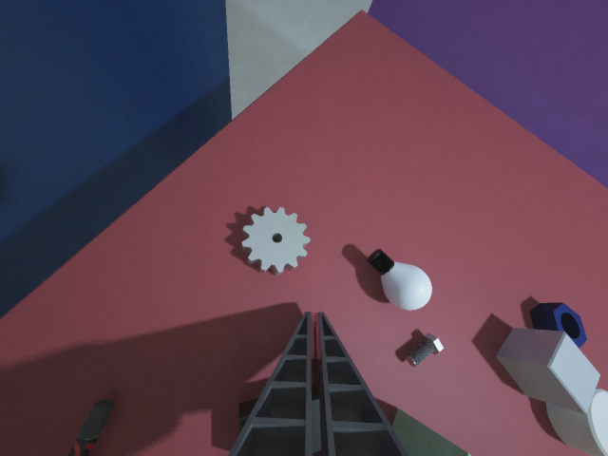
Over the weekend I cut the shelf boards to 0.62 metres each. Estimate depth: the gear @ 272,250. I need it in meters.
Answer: ~0.144 metres
